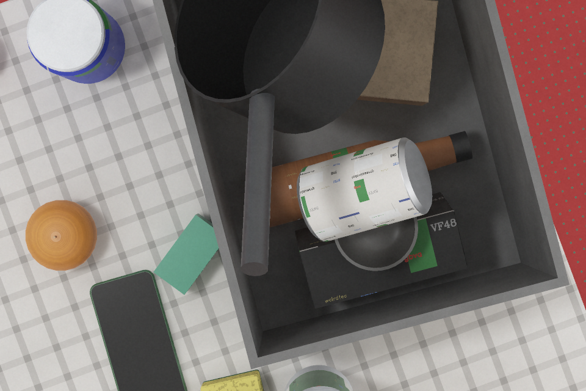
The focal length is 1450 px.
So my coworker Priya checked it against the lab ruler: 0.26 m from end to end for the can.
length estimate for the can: 0.26 m
